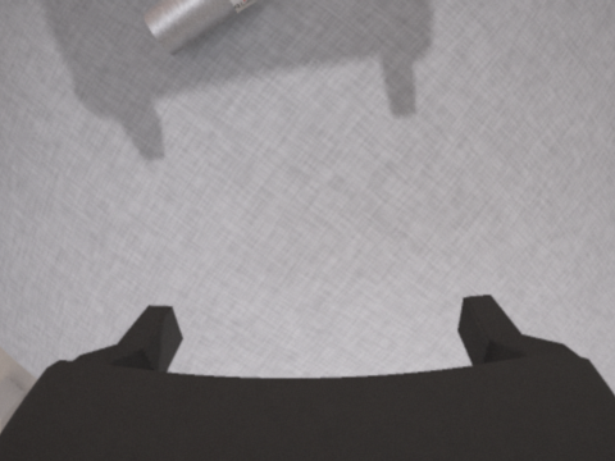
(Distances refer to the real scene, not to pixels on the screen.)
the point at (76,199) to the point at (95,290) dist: 53 mm.
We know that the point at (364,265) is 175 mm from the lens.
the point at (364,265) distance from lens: 175 mm.
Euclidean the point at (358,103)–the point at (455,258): 94 mm.
